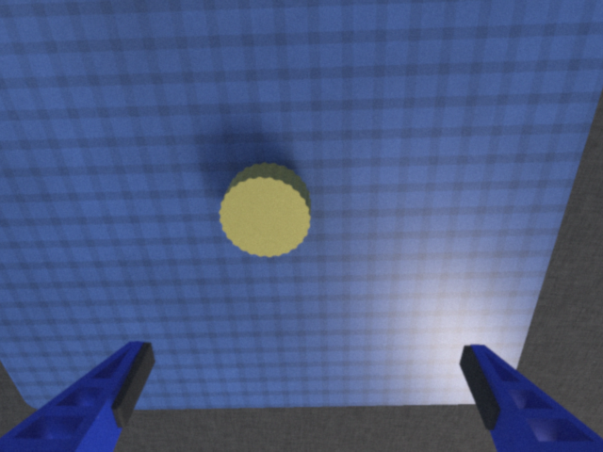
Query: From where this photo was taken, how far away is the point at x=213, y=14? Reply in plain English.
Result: The point at x=213, y=14 sits 0.202 m from the camera.
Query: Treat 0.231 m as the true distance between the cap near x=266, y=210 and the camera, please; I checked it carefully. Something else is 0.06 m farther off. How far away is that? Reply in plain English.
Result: It works out to 0.291 m.
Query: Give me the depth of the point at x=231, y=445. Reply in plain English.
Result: The depth of the point at x=231, y=445 is 0.383 m.
